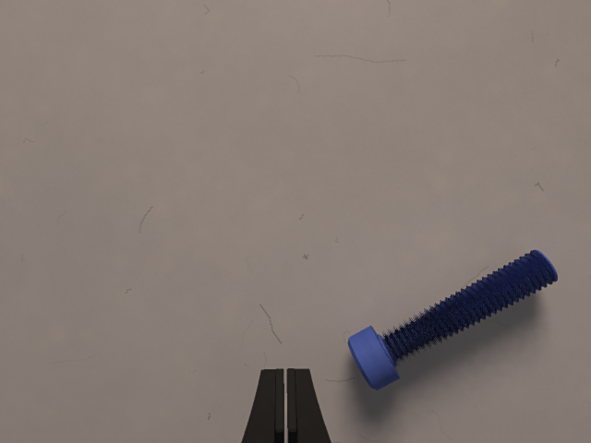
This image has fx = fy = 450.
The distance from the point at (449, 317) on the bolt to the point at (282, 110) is 9 cm.
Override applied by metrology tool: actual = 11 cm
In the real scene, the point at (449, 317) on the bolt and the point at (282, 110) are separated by 11 cm, point to point.
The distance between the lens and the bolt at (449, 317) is 18 cm.
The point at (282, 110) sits 20 cm from the camera.
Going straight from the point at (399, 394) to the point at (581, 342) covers 8 cm.
